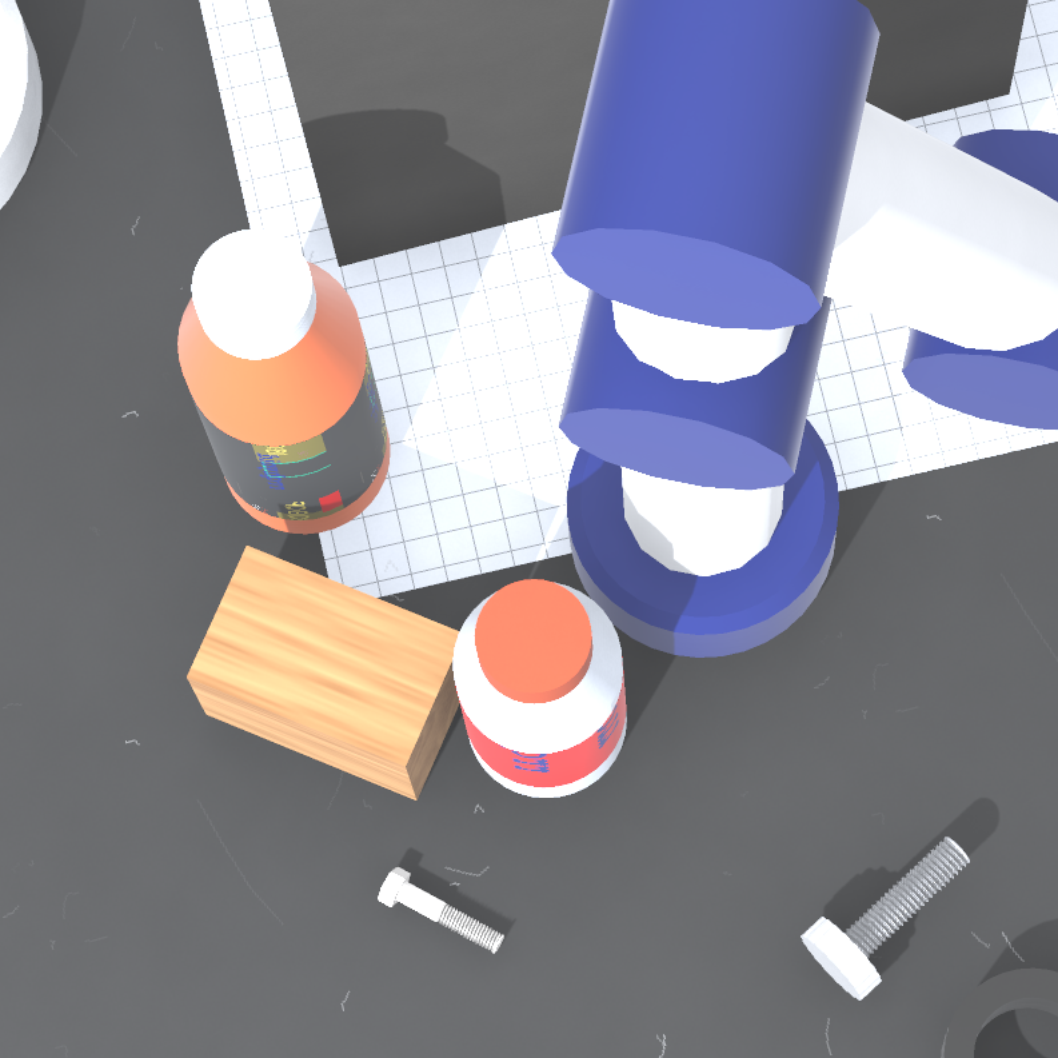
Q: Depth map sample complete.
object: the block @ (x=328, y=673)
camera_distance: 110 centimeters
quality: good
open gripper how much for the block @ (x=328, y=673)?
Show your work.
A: Distance ≈ 110.0 cm (from the question)
Opposite edges: (211, 623), (451, 721)
Size in pixels = √((451 - 211)² + (721 - 623)²) = 259 px
Focal length ≈ 4240 px
Real size = distance · size in pixels / focal length = 110.0 · 259 / 4240 = 6.7 cm
